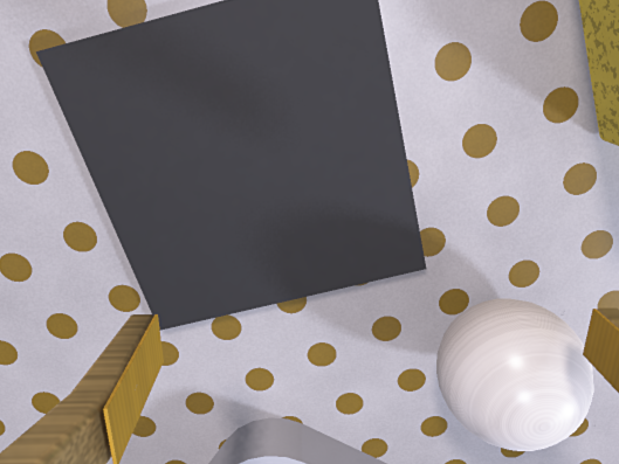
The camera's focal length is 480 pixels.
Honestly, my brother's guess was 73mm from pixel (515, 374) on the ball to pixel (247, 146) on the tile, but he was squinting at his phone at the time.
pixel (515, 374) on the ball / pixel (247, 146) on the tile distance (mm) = 93
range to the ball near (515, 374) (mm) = 123
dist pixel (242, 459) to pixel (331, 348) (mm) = 47
